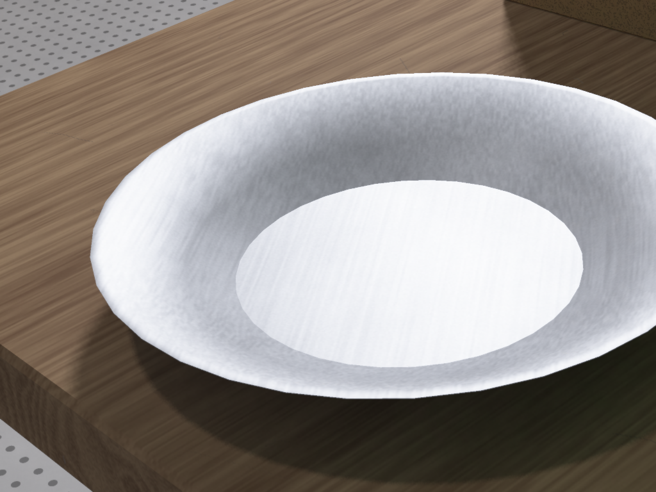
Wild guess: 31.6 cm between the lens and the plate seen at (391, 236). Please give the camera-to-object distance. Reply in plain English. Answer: I'd say 42.6 cm.
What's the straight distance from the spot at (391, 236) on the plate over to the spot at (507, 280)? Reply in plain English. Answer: ~4 cm
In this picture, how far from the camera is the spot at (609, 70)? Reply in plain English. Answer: Roughly 51.4 cm.
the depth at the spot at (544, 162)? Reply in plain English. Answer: The spot at (544, 162) sits about 44.3 cm away.
